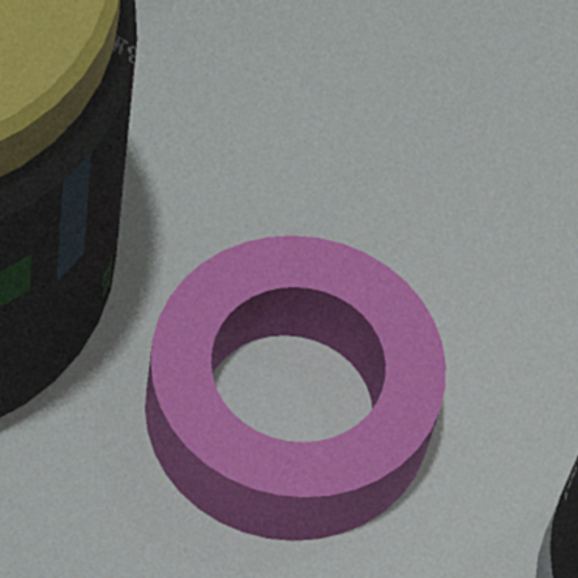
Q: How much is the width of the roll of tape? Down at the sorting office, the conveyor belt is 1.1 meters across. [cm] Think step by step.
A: Distance ≈ 53.3 cm
Edge pixels: (152, 352), (435, 423)
Size in pixels = √((435 - 152)² + (423 - 352)²) = 292 px
Focal length ≈ 2930 px
Physical size = distance × size in pixels / focal length = 53.3 × 292 / 2930 = 5.3 cm
